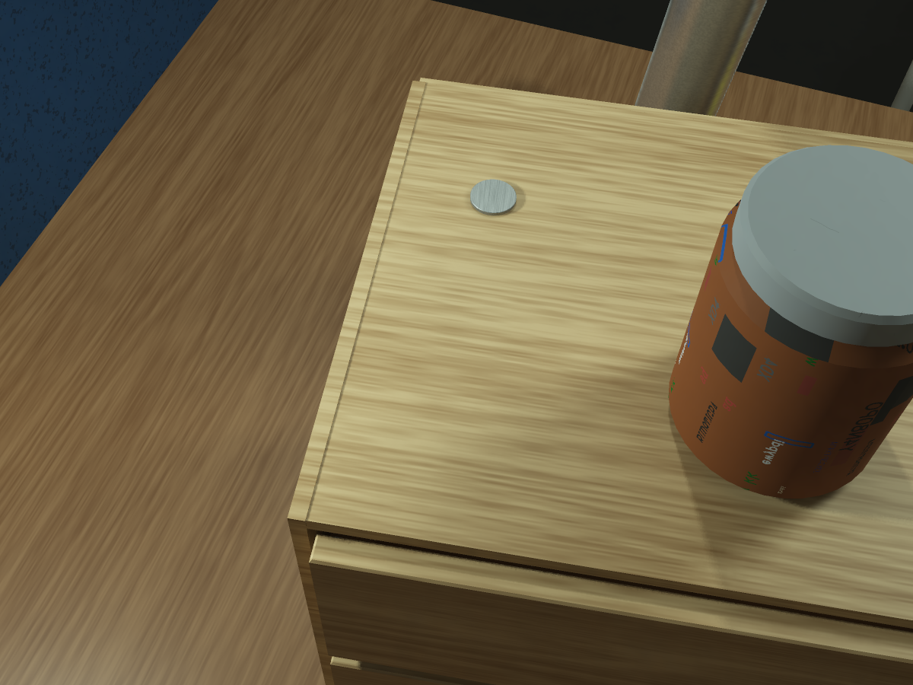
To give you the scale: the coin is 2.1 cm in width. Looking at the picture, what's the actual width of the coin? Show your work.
Real size = 2.1 cm, as given
No estimate is needed, so the answer is 2.1 cm.
